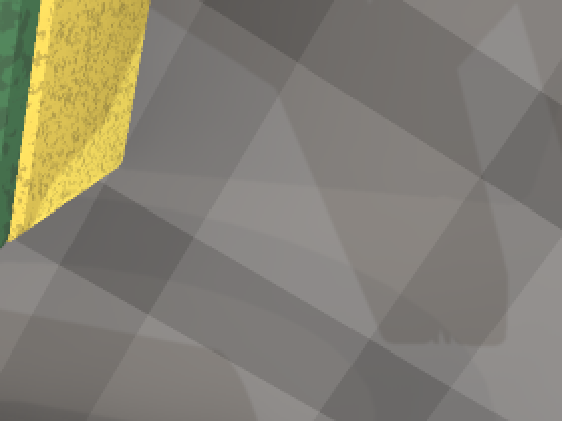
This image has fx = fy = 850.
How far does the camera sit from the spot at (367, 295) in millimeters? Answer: 121 mm
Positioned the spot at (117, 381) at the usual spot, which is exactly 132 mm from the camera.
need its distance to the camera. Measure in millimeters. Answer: 132 mm
